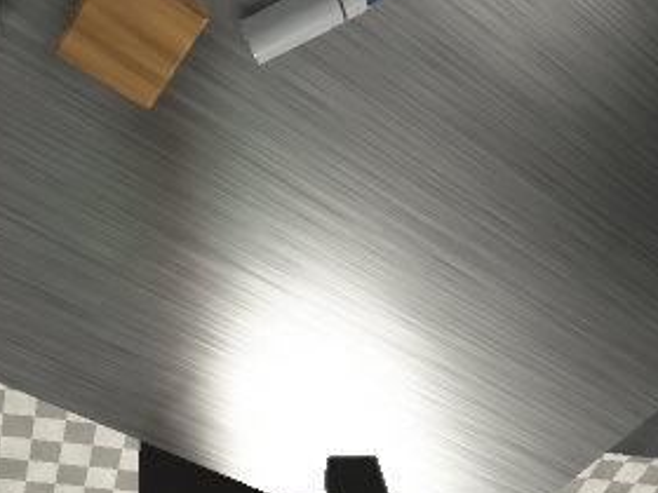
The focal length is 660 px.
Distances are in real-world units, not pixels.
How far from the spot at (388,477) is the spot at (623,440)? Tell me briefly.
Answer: Straight line: 11.1 cm.
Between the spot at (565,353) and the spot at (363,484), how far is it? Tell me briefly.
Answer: roughly 21.7 cm
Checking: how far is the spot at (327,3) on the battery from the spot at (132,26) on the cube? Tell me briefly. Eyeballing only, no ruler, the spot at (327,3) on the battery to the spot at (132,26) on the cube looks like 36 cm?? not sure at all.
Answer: Roughly 5.8 cm.
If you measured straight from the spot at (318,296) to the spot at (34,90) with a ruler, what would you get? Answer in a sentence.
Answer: It's about 13.1 cm.
